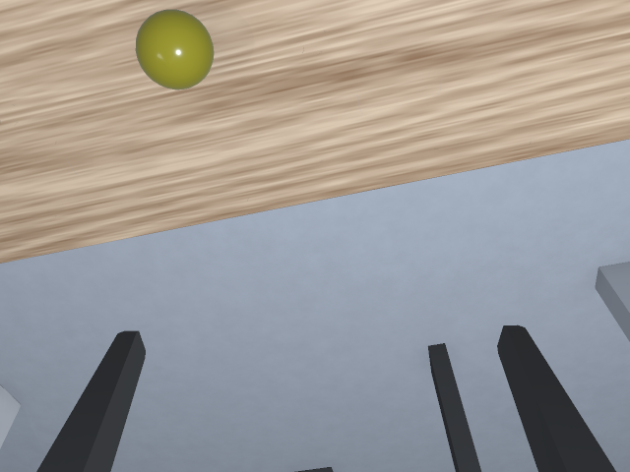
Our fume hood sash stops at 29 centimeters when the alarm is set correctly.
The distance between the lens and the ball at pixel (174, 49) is 35.8 centimeters.
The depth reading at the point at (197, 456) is 204.3 centimeters.
